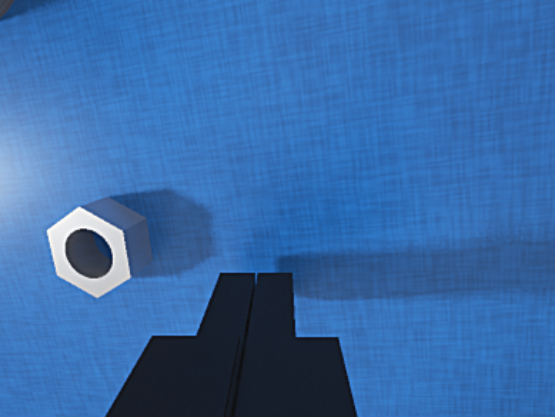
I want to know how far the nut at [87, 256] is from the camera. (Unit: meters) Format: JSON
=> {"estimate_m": 0.151}
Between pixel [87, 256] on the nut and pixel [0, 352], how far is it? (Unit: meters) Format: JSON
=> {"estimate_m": 0.088}
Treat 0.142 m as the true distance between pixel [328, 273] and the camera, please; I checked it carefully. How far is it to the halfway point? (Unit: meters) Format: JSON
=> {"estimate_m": 0.071}
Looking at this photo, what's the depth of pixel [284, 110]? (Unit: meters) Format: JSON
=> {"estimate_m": 0.129}
